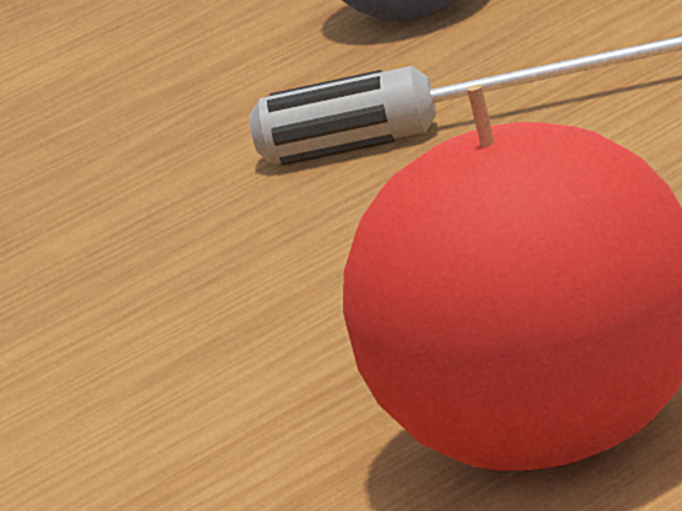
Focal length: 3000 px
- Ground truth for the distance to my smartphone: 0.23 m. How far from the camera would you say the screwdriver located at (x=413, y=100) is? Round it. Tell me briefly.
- 0.66 m.
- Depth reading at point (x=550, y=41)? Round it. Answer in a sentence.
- The camera is 0.7 m from point (x=550, y=41).
